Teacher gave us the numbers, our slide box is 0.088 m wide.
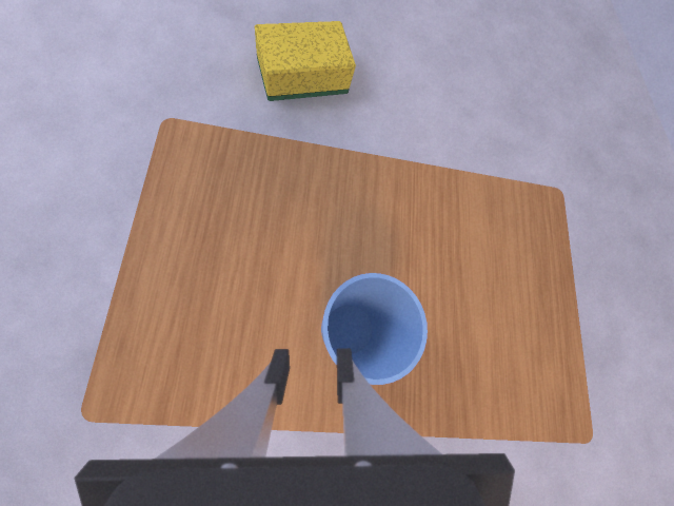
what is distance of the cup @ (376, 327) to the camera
It's roughly 0.262 m from the lens.
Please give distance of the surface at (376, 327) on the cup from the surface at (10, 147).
It comes to 0.342 m.
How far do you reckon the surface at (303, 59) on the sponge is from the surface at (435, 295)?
Just about 0.253 m.
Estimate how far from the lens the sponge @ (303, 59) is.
Its depth is about 0.29 m.
